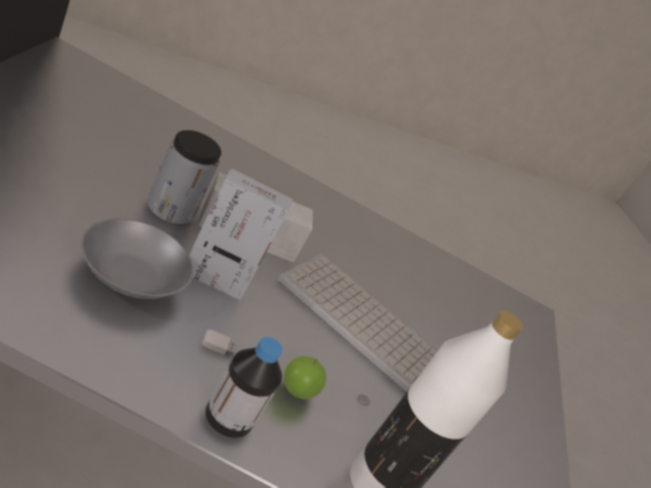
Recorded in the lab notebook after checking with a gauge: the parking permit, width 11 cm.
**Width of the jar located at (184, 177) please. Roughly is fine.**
about 8 cm

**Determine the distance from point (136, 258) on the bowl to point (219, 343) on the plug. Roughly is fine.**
about 19 cm

